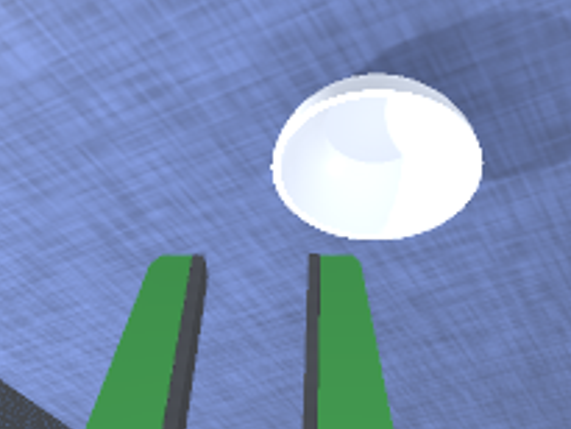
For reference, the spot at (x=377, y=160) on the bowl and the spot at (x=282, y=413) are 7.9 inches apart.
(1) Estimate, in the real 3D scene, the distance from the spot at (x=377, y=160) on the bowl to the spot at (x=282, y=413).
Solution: 7.9 inches.
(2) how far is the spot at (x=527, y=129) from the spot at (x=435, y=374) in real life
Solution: 6.7 inches.
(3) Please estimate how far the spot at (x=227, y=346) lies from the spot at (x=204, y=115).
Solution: 5.9 inches.
